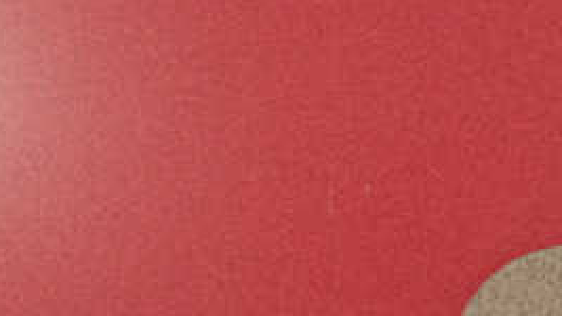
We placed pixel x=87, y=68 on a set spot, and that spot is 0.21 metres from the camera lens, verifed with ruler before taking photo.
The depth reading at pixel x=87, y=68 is 0.21 metres.
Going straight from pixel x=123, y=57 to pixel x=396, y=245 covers 0.1 metres.
